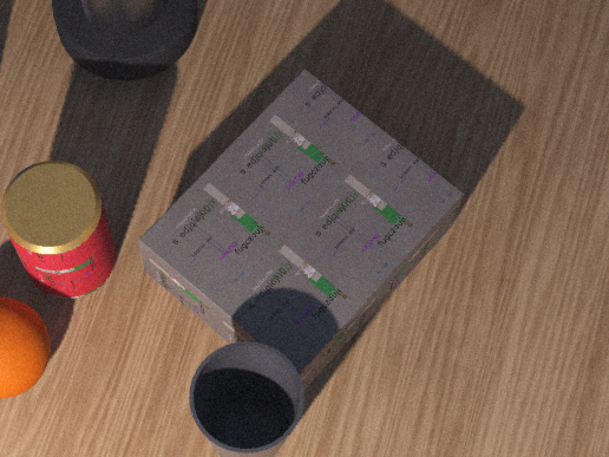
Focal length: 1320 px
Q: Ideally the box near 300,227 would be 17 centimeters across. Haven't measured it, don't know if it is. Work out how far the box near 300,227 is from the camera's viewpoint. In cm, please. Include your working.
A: Real size ≈ 20.1 cm
Edges: (211, 326), (385, 132)
Size in pixels = sqrt((385 - 211)^2 + (326 - 132)^2) = 261 px
Distance = focal length * real size / size in pixels = 1320 * 20.1 / 261 = 101.7 cm
